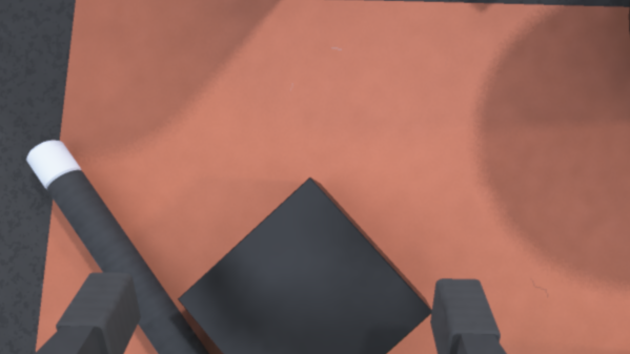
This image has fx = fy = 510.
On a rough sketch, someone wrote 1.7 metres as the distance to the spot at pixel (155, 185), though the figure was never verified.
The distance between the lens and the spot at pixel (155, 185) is 0.182 metres.
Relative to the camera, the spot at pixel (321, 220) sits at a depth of 0.147 metres.
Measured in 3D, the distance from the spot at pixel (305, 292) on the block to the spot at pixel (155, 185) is 0.071 metres.
